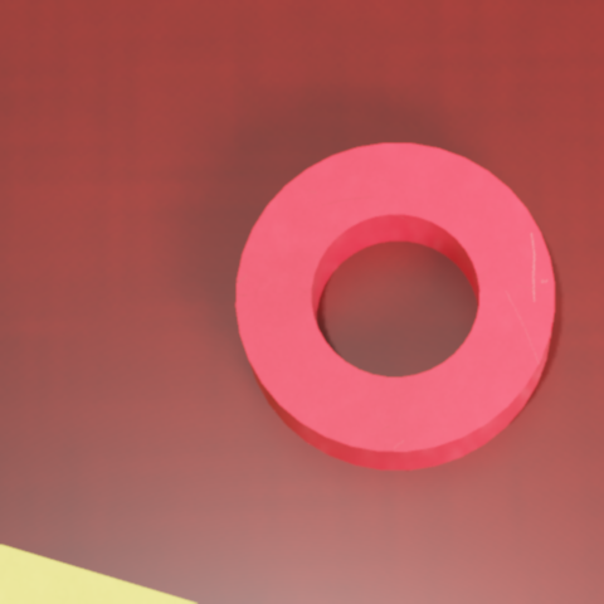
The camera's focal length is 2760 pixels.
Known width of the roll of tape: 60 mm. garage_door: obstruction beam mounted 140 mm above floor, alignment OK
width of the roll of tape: 60 mm.
